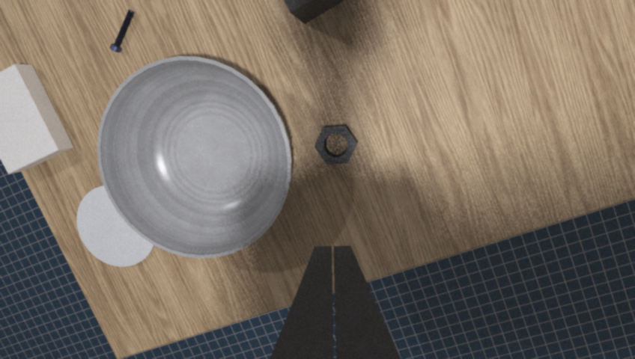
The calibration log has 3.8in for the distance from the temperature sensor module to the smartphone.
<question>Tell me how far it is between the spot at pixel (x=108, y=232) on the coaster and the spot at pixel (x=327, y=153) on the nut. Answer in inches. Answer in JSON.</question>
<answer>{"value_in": 9.4}</answer>
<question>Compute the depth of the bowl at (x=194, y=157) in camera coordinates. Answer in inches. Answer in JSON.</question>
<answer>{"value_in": 15.8}</answer>
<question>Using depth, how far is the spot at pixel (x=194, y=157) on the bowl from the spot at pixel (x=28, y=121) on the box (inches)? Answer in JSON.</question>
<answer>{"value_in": 6.2}</answer>
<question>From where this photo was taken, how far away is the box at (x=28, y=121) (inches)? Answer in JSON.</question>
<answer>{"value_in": 15.8}</answer>
